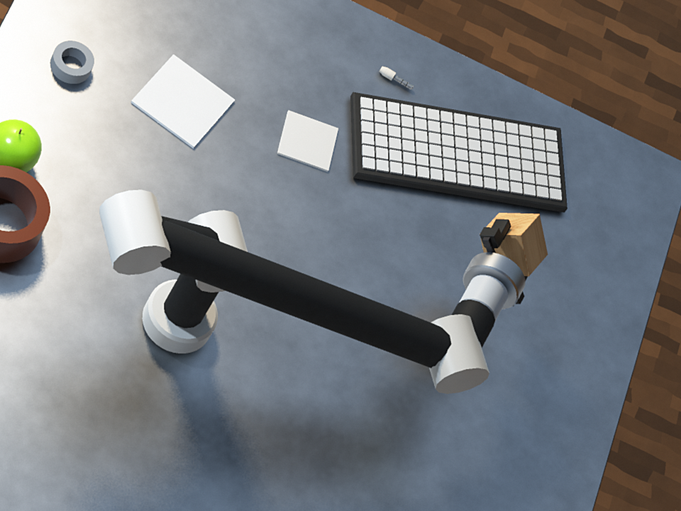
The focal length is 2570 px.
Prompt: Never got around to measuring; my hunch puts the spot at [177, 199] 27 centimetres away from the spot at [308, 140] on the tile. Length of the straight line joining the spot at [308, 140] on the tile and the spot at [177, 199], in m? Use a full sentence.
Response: The Euclidean distance from the spot at [308, 140] on the tile to the spot at [177, 199] measures 0.21 m.

